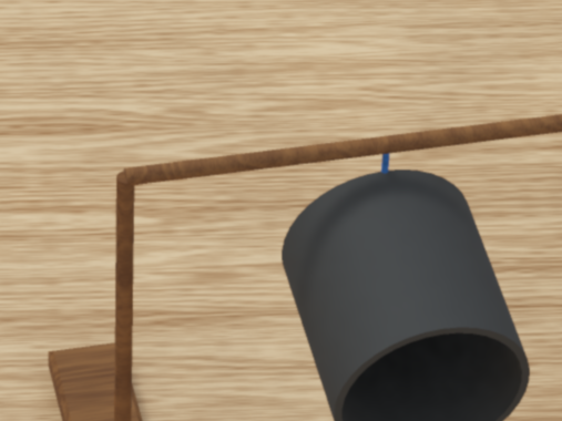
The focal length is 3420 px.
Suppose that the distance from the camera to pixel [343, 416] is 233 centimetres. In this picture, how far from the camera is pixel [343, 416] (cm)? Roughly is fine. 233
